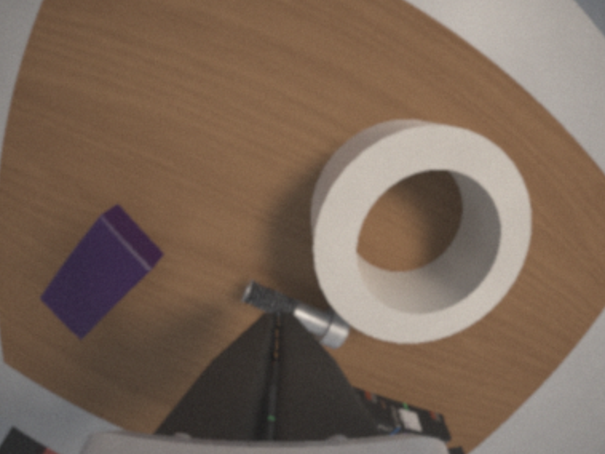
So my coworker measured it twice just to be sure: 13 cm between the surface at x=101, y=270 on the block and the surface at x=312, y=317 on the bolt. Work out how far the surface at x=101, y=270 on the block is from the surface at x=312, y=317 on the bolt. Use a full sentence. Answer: As the crow flies, the surface at x=101, y=270 on the block to the surface at x=312, y=317 on the bolt is 13 cm.
